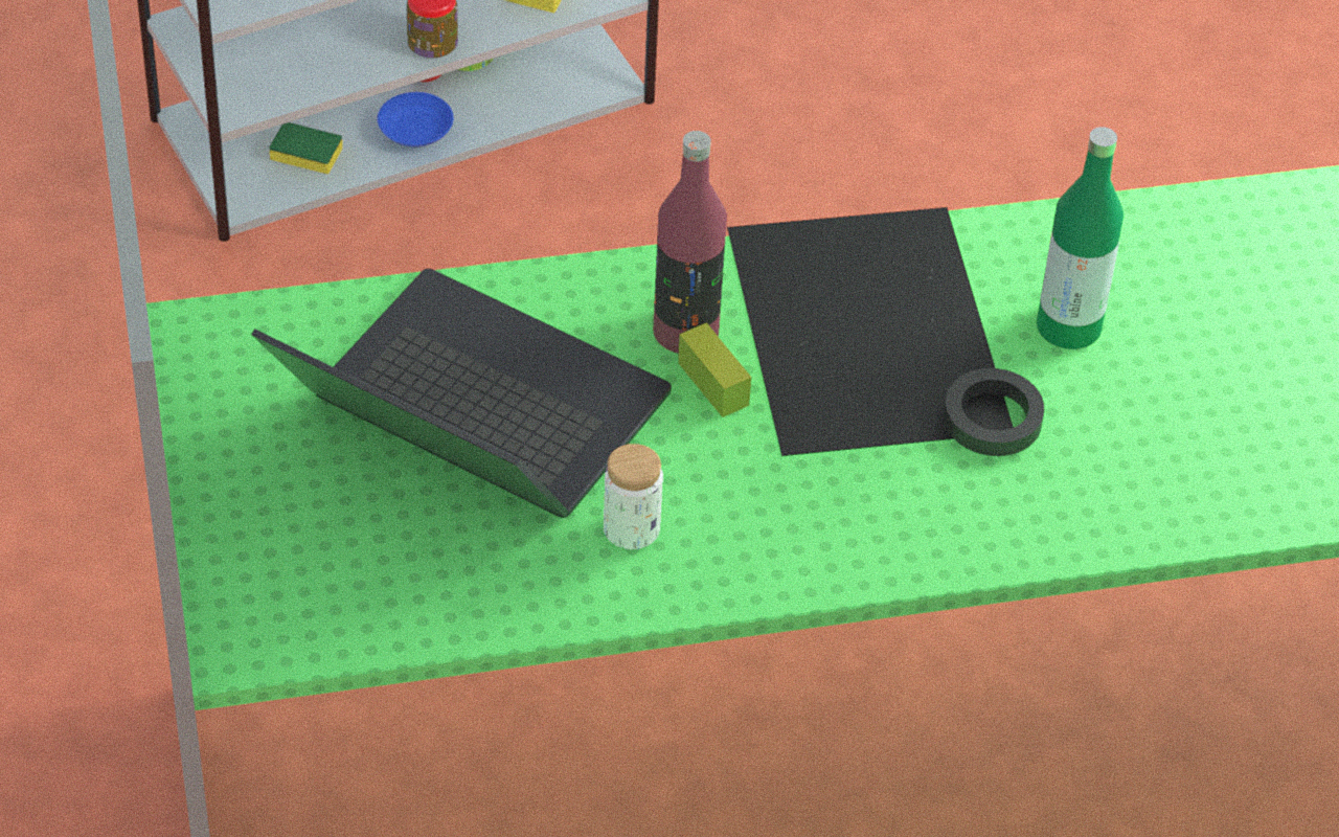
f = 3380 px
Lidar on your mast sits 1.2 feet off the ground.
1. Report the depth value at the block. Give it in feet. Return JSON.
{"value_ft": 12.4}
